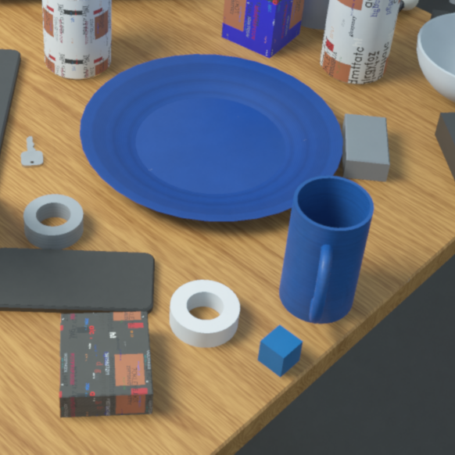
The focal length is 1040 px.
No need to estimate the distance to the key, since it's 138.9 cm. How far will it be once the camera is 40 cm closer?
98.9 cm.
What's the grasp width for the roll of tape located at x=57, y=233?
7.1 cm.
